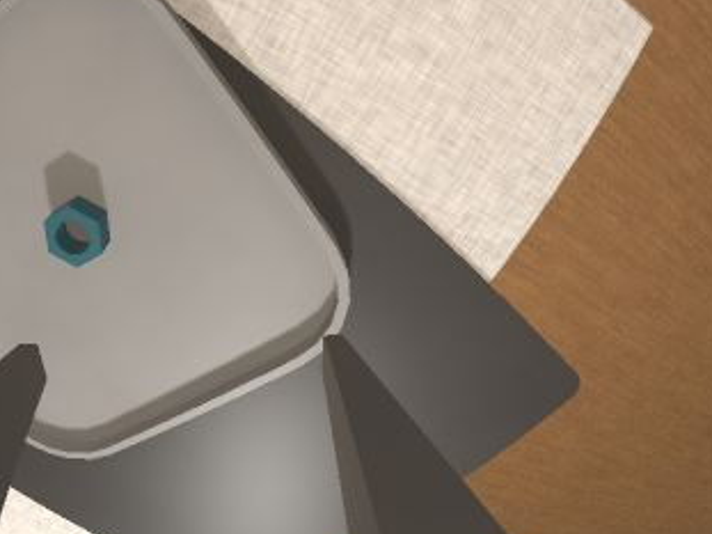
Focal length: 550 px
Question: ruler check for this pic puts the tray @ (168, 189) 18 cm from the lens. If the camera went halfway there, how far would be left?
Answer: That would be 9 cm.

